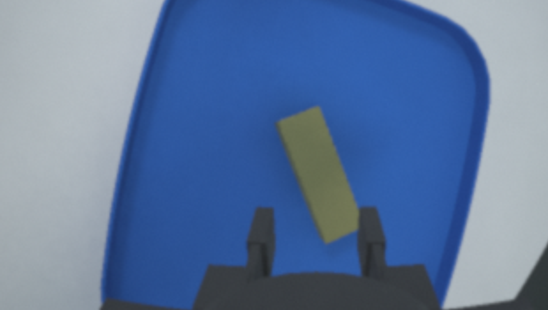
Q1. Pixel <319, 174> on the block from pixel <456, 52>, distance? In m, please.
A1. 0.144 meters

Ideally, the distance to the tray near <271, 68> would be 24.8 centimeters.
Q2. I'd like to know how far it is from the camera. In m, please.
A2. 0.235 meters

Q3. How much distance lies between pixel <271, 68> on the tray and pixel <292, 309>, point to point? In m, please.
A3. 0.191 meters

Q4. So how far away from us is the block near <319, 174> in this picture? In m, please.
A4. 0.226 meters

